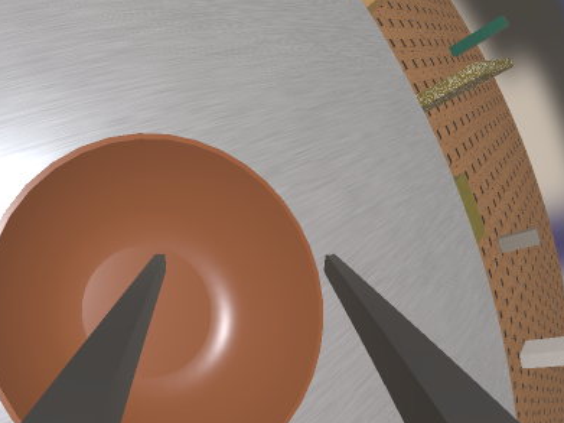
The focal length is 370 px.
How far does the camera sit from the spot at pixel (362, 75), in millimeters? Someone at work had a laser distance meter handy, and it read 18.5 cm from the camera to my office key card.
Roughly 366 millimetres.
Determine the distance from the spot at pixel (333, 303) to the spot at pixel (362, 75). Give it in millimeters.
Straight line: 232 millimetres.
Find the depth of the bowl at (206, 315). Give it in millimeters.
Looks like 207 millimetres.
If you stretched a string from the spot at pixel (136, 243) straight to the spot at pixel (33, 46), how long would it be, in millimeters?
Around 140 millimetres, point to point.
